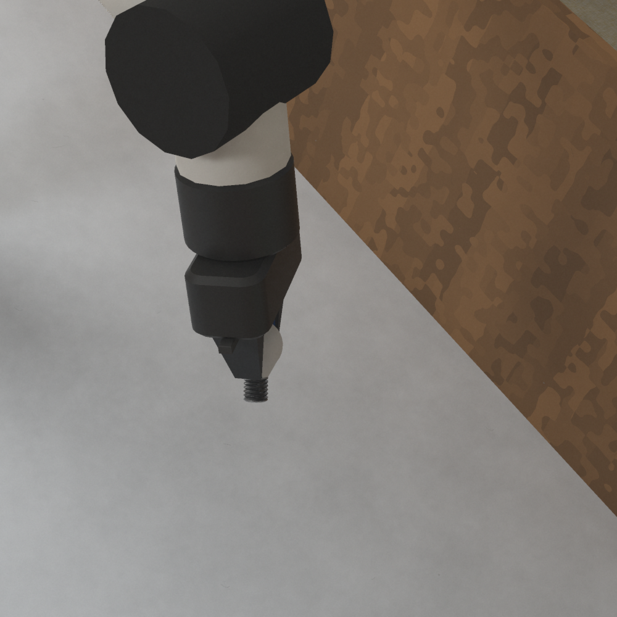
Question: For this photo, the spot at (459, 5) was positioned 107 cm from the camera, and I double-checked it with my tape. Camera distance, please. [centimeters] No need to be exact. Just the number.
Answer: 107

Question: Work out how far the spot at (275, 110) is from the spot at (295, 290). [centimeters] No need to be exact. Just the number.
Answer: 47

